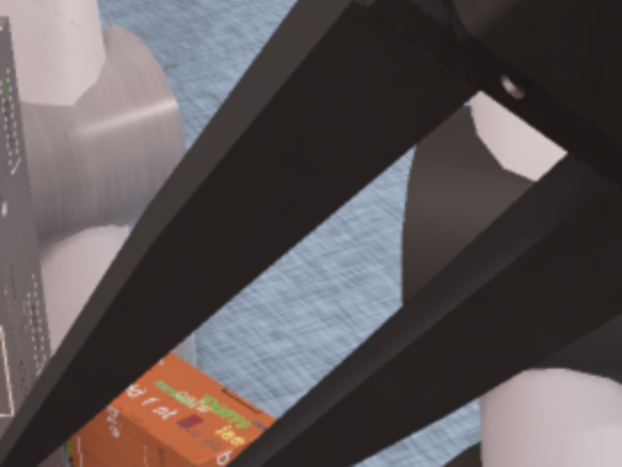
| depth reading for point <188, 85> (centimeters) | 154.2 |
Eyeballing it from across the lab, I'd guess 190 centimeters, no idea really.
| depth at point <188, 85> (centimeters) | 154.2 |
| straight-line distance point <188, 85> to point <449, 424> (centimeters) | 44.9 |
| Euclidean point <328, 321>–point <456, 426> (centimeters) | 12.5 |
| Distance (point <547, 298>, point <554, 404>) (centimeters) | 50.9 |
